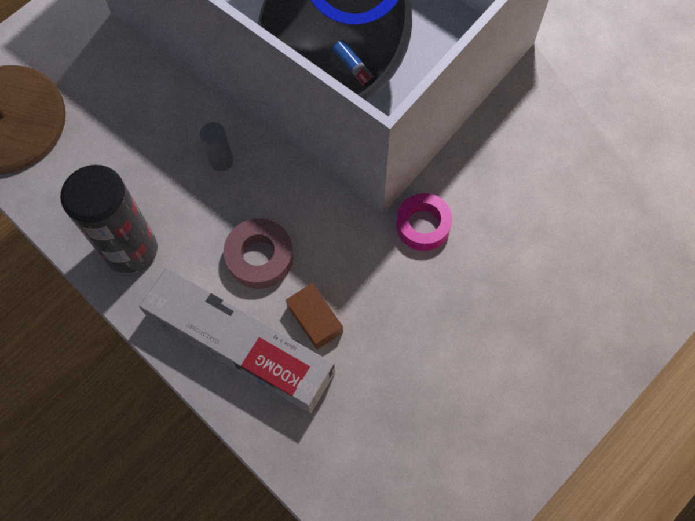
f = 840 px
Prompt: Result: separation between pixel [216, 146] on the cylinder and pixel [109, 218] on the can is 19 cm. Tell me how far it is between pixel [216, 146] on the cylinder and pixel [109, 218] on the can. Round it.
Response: 19 cm

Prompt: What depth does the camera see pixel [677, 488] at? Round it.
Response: About 55 cm

